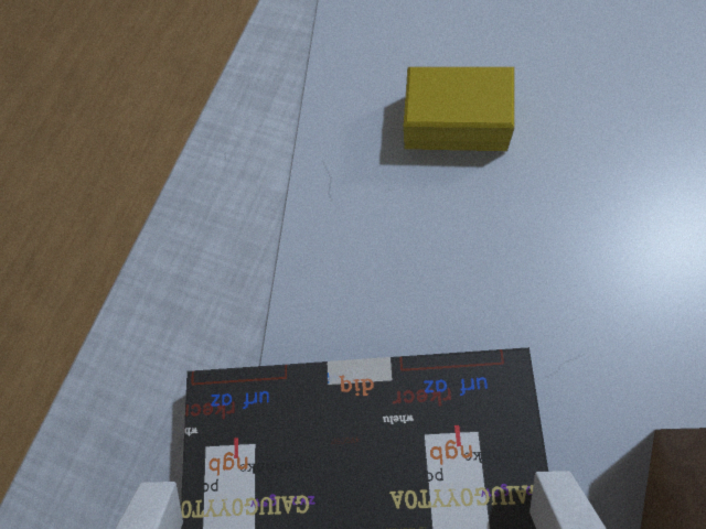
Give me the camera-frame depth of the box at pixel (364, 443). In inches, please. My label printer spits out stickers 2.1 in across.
The depth is 6.2 in.

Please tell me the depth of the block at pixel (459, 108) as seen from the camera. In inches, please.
7.5 in, roughly.

